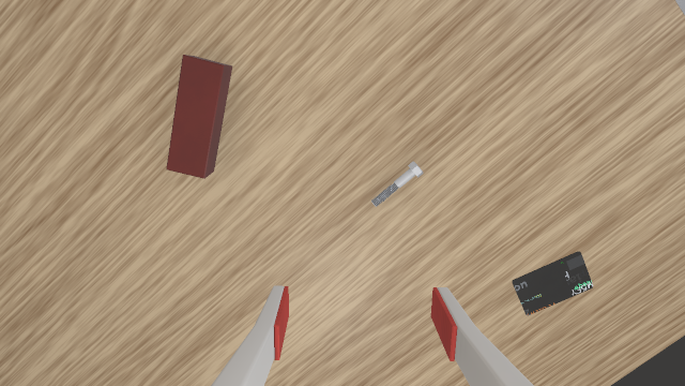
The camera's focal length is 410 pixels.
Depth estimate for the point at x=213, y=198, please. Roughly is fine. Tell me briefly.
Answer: Looks like 0.46 m.
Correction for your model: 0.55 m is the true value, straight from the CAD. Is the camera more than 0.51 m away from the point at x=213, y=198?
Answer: Yes.
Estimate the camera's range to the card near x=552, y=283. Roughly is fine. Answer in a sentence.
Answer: It's 0.59 m away.
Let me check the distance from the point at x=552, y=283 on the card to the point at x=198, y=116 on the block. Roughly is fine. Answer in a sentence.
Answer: I get 0.53 m.
